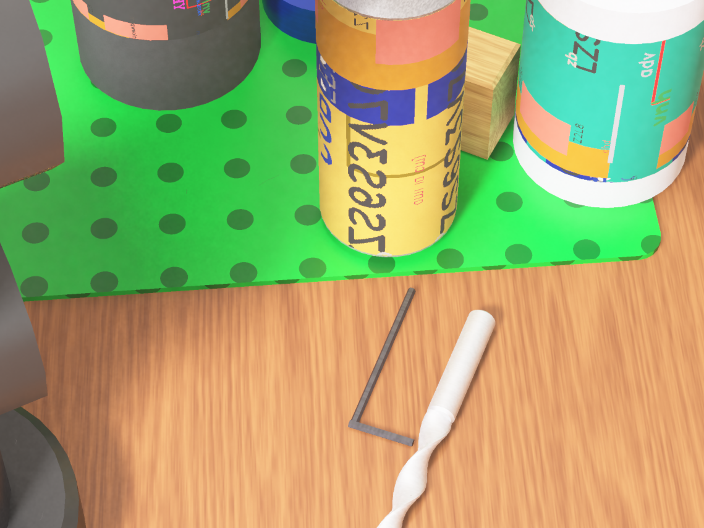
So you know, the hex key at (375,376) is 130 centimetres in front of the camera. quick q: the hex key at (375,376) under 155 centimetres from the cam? yes
